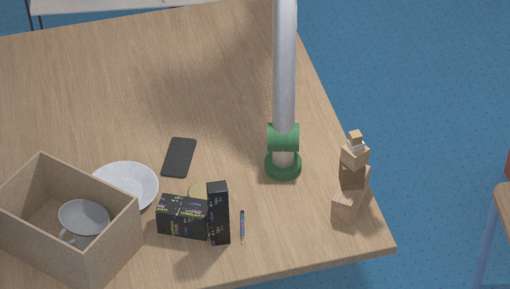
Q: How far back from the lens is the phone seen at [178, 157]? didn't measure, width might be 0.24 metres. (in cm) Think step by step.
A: True span ≈ 7.0 cm
Edges: (166, 153), (190, 161)
Span in pixels = √((190 - 166)² + (161 - 153)²) = 25 px
Focal length ≈ 970 px
Distance from the camera = focal length · true span / span in pixels = 970 · 7.0 / 25 = 271.6 cm
